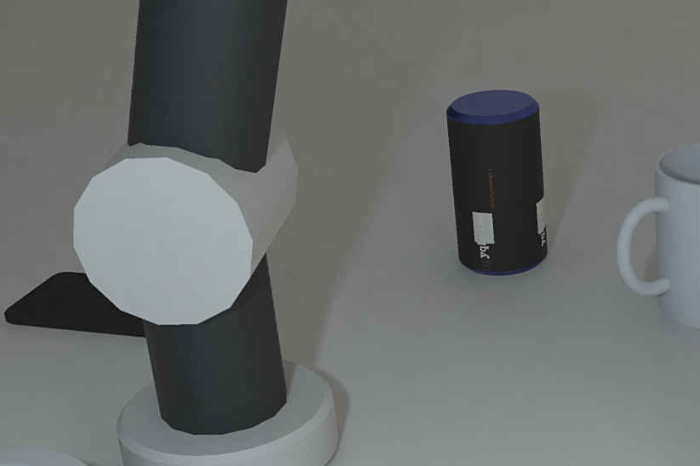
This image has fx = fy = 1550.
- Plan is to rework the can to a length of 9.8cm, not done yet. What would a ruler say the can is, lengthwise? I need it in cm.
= 13.2
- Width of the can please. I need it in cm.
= 6.5
